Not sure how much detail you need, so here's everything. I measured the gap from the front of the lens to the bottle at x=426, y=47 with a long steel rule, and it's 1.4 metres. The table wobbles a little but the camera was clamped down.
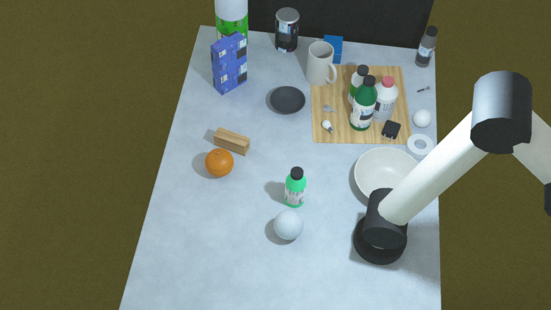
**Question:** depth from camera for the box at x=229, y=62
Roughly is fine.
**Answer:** Seen from the camera, the box at x=229, y=62 lies at a depth of 1.3 metres.

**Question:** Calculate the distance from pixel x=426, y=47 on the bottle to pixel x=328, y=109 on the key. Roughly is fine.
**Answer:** The 3D distance between pixel x=426, y=47 on the bottle and pixel x=328, y=109 on the key comes to 0.3 metres.

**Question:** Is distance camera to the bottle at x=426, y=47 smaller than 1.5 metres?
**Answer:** yes

